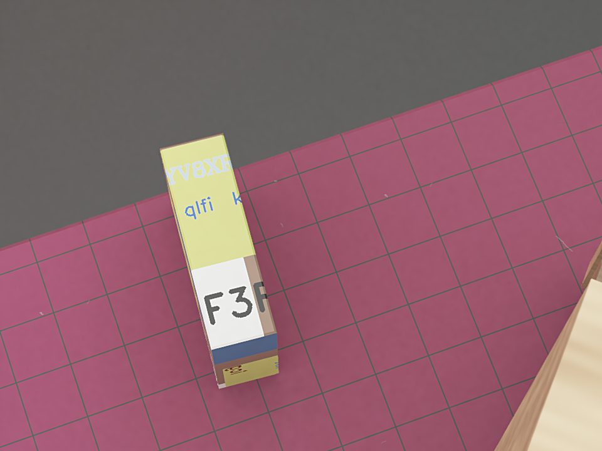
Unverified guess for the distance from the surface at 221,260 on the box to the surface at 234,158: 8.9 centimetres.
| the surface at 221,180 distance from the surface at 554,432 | 42.1 centimetres. |
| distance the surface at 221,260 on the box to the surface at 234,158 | 109.2 centimetres. |
